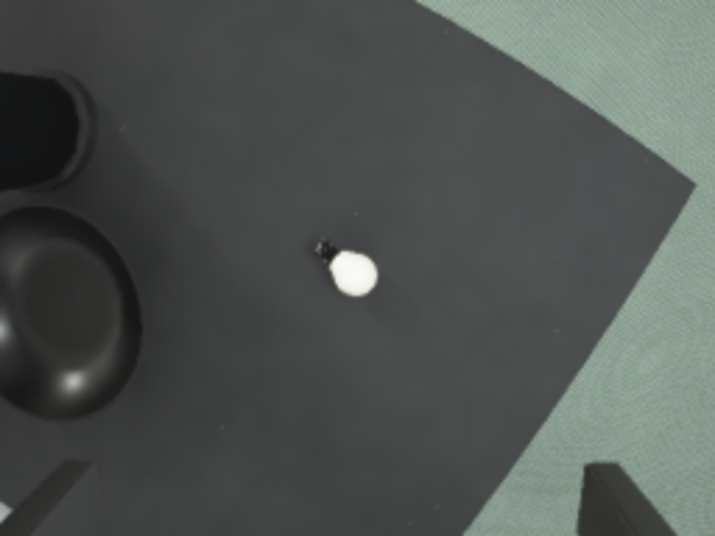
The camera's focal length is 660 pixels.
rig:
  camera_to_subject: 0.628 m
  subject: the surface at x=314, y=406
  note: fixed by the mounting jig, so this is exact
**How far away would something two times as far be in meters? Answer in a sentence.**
That would be 1.256 m.

